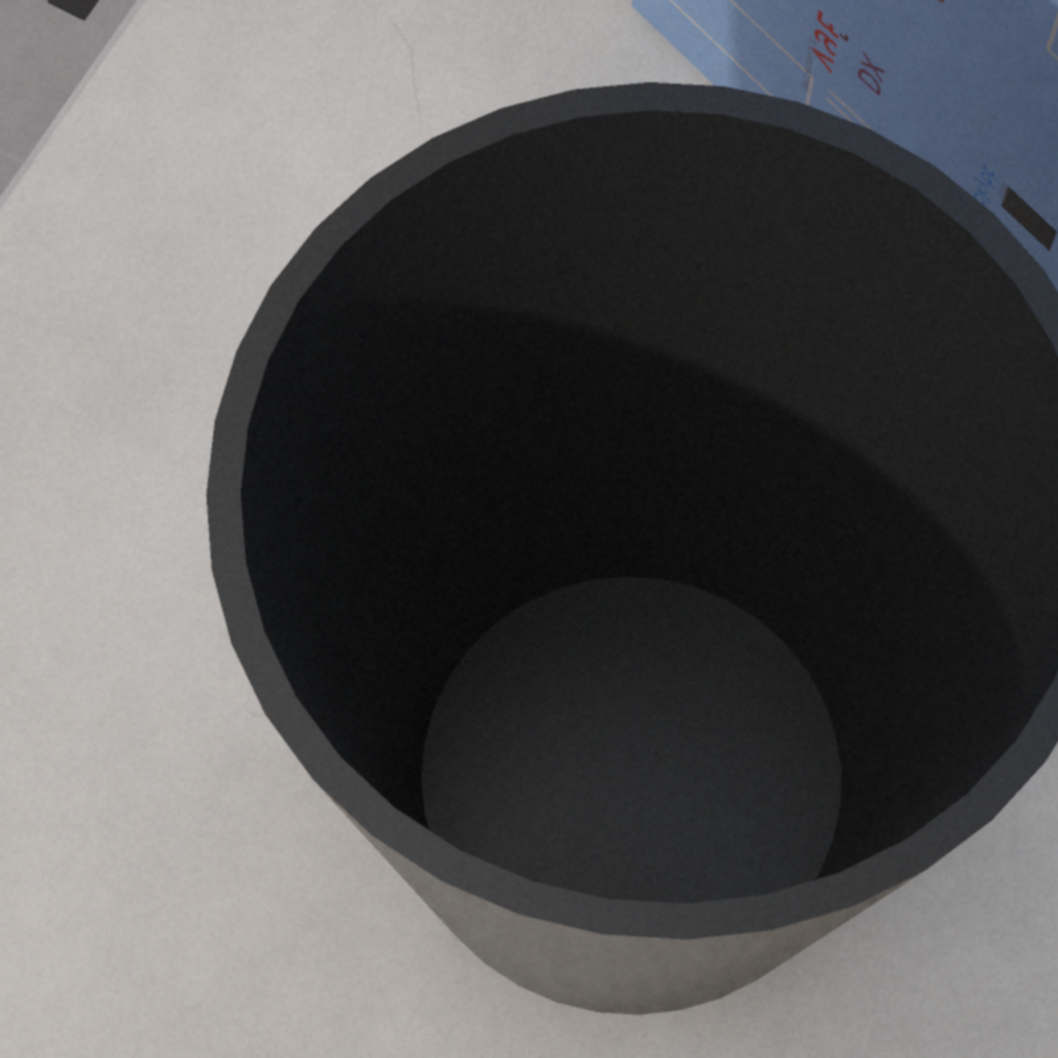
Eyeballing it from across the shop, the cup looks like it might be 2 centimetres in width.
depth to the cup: 31.8 centimetres
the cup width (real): 8 centimetres
